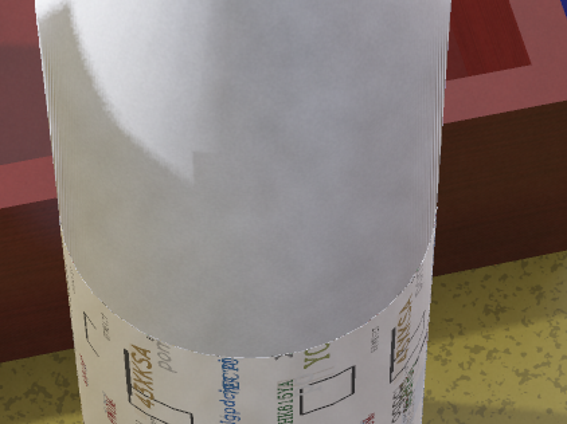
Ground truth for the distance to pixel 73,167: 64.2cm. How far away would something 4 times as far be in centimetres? 256.8
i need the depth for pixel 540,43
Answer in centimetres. 82
